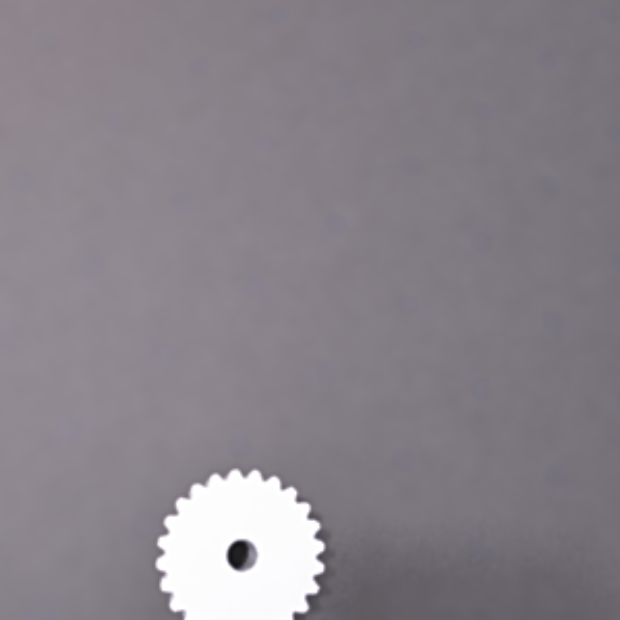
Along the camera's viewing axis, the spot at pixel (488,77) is 22.8 cm out.
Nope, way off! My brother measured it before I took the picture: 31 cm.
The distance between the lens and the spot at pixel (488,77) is 31 cm.
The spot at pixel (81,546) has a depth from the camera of 23.1 cm.
